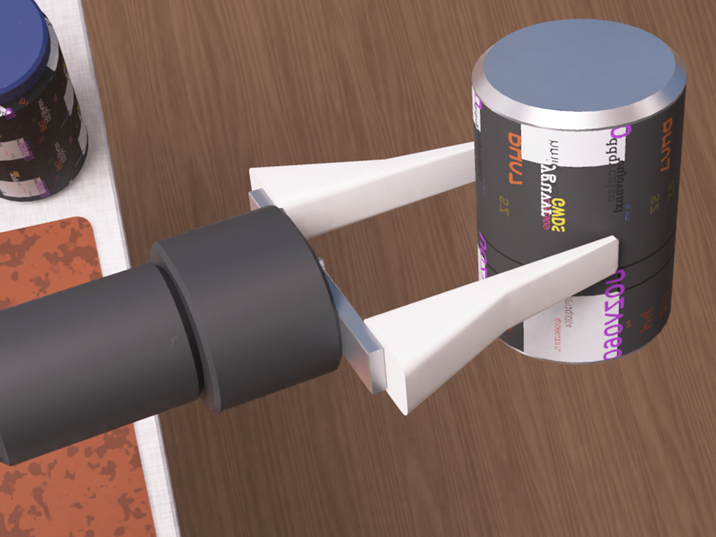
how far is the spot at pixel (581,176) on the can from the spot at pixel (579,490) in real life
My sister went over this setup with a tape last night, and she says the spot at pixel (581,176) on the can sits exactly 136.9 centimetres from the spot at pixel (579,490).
I get 136.9 centimetres.
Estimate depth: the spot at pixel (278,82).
That's 199.5 centimetres.
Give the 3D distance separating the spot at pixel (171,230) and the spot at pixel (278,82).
26.8 centimetres
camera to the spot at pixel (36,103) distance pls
The depth is 82.7 centimetres.
